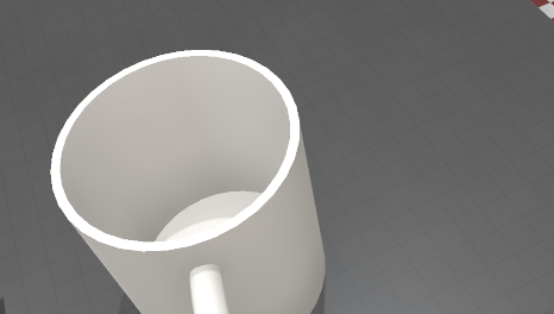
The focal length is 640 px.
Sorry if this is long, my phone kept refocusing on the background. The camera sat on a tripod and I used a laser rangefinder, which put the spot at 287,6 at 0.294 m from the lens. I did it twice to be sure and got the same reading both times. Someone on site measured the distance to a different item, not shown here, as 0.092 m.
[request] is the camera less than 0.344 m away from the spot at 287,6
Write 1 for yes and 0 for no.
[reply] 1
